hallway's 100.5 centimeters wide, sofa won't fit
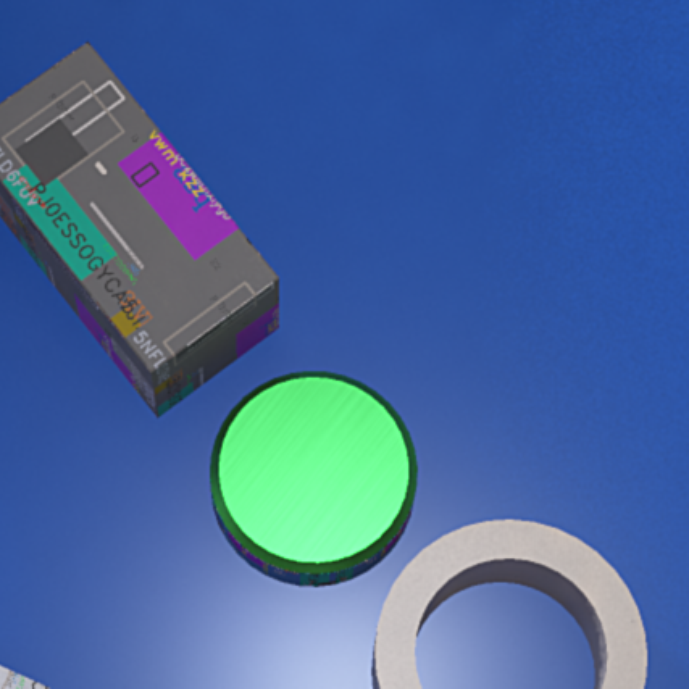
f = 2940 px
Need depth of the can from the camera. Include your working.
True span ~ 8.4 cm
Opposite edges: (210, 479), (417, 479)
Apparent span = 417 - 210 = 207 px
Distance from the camera = focal length * true span / apparent span = 2940 * 8.4 / 207 = 119.3 cm
